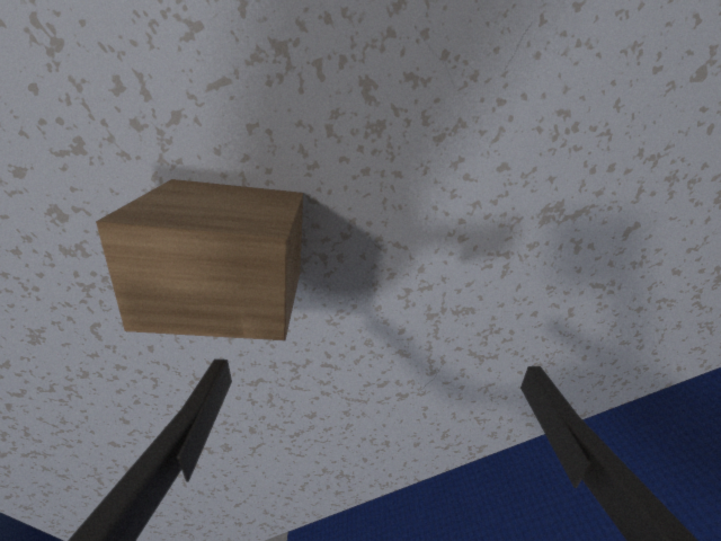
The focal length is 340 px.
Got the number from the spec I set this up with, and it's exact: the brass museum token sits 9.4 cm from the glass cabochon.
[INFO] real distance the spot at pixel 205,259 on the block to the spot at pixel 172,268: 1.3 cm
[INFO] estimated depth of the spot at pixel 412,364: 24.3 cm
